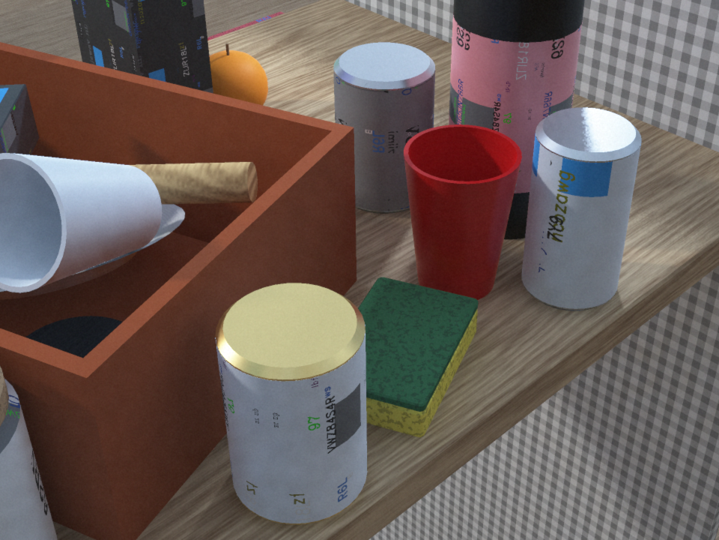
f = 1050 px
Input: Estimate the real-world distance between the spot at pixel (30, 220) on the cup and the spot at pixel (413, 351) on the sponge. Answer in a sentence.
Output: It comes to 9.1 inches.
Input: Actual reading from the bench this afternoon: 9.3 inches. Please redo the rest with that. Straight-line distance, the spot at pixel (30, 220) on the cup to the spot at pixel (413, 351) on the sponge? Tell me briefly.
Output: 9.3 inches
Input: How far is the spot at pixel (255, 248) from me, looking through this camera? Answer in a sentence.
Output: That's 23.6 inches.
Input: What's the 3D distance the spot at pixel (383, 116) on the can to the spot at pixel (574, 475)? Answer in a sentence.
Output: I get 24.4 inches.
